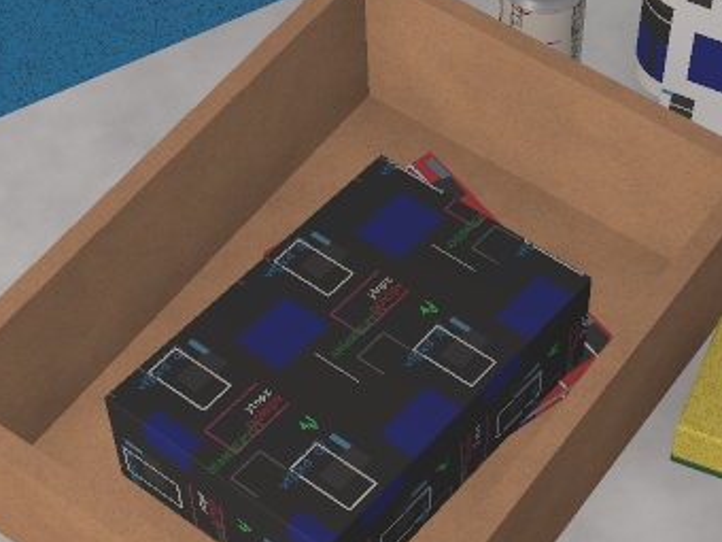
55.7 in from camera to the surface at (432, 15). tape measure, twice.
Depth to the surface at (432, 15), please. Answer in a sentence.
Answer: The depth is 55.7 in.
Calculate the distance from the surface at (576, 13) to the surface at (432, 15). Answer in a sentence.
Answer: It comes to 4.4 in.
